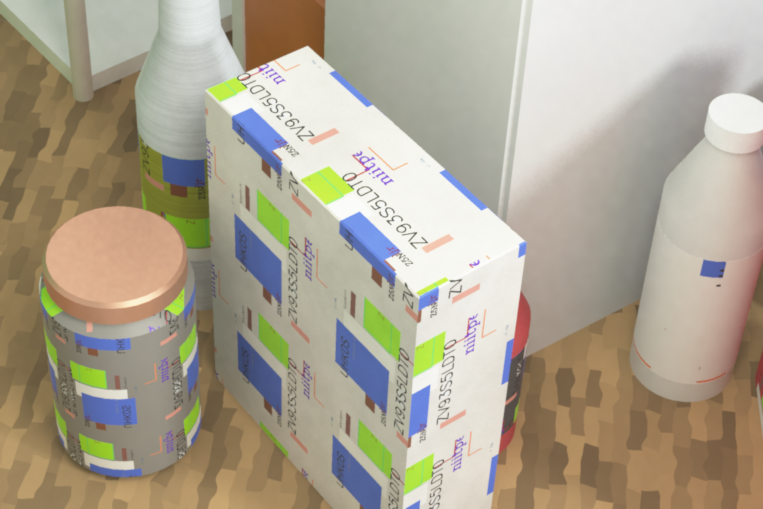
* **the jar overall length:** 14.3 cm.
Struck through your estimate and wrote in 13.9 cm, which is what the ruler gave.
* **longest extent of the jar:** 13.9 cm.
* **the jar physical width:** 7.1 cm.
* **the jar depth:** 84 cm.
